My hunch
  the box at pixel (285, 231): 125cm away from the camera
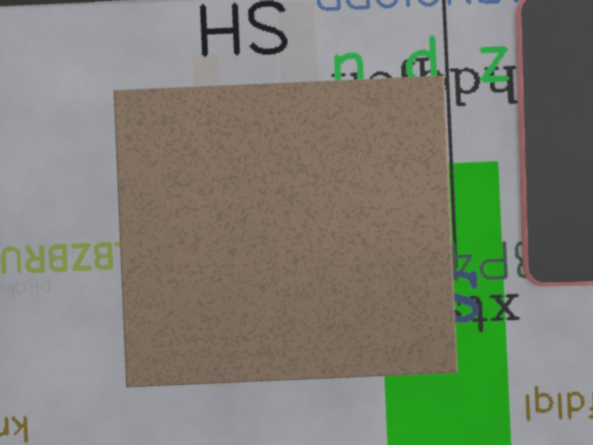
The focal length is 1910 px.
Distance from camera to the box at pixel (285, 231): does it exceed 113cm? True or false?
False.

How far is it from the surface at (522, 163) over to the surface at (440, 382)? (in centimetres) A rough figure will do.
Around 12cm.

